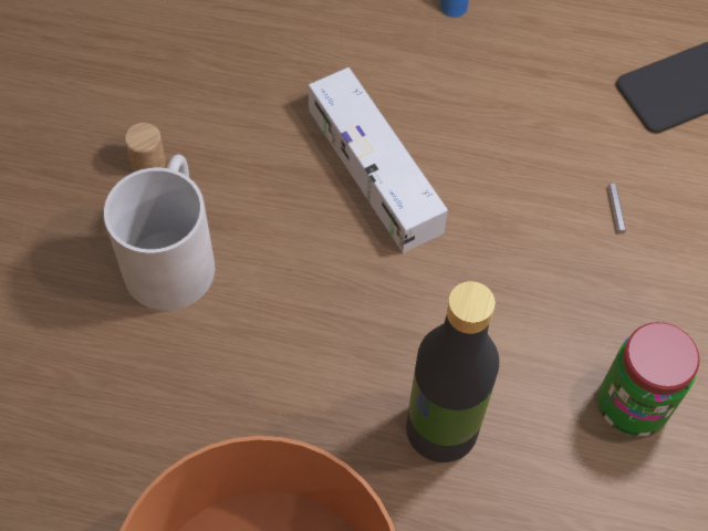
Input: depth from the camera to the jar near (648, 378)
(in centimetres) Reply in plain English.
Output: That's 88.3 centimeters.
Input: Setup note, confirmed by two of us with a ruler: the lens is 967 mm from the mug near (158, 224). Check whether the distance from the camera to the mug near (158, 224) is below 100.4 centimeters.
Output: Yes
